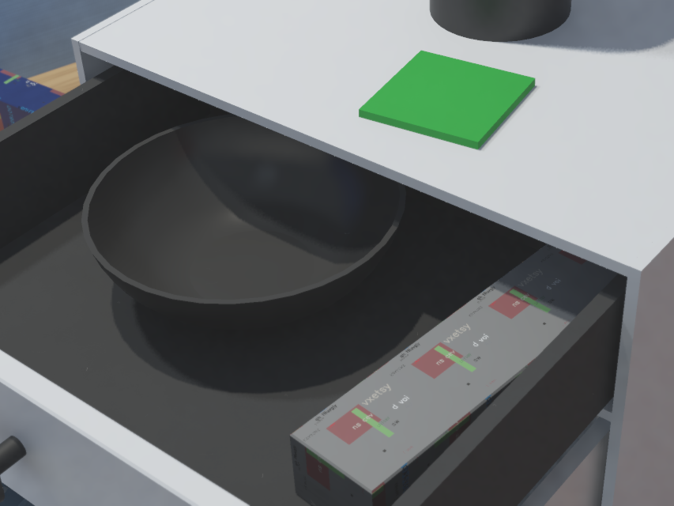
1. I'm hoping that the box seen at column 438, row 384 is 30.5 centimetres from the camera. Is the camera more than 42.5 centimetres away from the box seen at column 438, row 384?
yes
